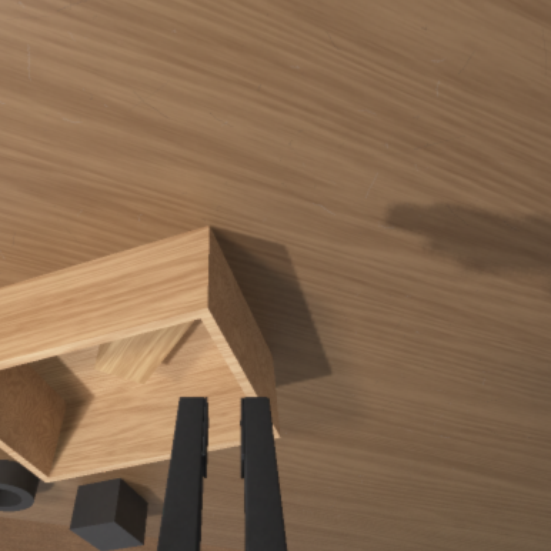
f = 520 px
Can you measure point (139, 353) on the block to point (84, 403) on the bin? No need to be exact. Approx. 3 inches.
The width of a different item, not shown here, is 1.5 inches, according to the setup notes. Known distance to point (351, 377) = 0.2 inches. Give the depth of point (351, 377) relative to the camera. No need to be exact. It looks closer to 13 inches, so I'd double-check that 0.2 inches.
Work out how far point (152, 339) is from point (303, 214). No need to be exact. Approx. 4 inches.
